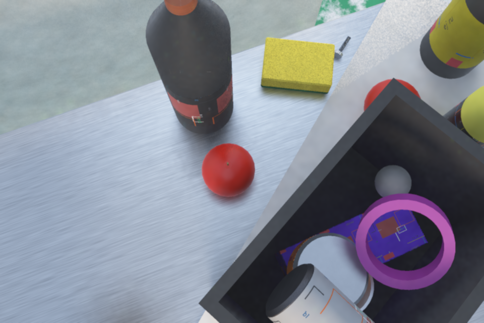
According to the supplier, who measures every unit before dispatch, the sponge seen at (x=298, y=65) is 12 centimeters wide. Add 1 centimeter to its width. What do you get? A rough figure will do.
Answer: 13 centimeters
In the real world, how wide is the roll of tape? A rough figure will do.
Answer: around 11 centimeters
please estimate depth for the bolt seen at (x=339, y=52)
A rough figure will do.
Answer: around 89 centimeters
